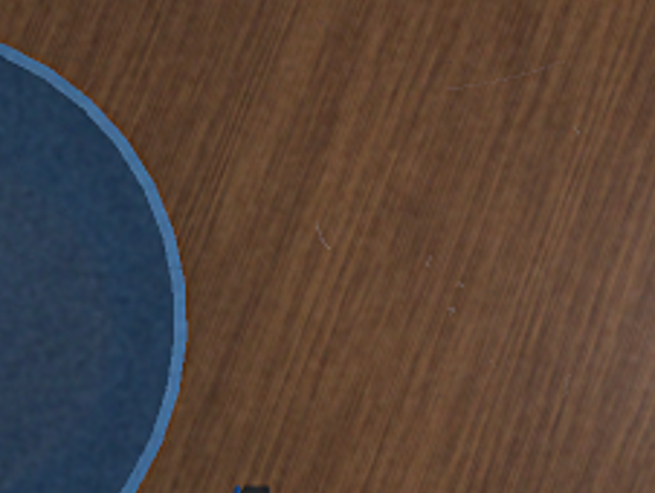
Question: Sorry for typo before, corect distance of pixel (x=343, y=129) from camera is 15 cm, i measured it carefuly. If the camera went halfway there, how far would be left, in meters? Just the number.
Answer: 0.075

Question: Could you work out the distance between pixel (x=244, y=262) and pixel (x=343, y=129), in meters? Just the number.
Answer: 0.04

